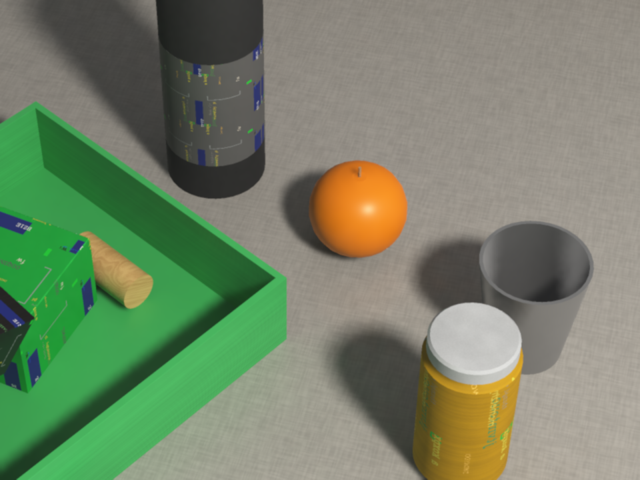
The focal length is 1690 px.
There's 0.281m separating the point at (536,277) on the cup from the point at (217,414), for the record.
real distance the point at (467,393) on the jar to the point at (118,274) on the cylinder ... 0.342m
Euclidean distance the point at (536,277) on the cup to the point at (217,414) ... 0.281m
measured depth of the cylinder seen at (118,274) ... 1.383m
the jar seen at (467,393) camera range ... 1.188m
